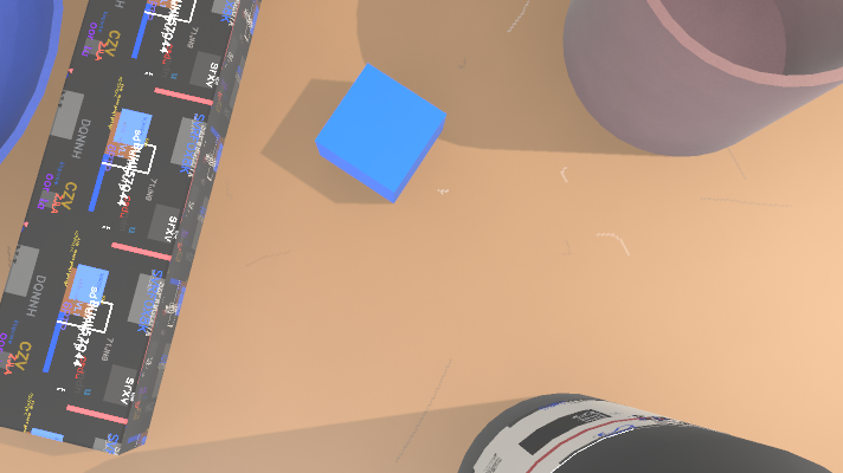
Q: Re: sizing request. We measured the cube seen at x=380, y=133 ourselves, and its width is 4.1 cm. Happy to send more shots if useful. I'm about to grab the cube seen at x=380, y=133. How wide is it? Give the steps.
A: Physical size ≈ 4.1 cm, as given
Answer: 4.1 cm
